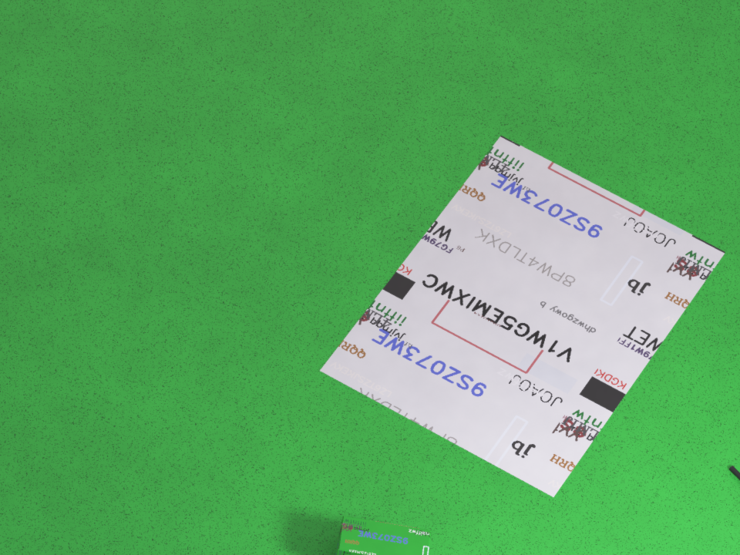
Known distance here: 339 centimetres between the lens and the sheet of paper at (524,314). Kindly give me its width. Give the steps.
Depth = 339.0 cm (as stated)
Opposite edges: (421, 240), (630, 387)
Apparent span = sqrt((630 - 421)^2 + (387 - 240)^2) = 256 px
Focal length ≈ 4190 px
Physical span = depth * apparent span / focal length = 339.0 * 256 / 4190 = 20.7 cm
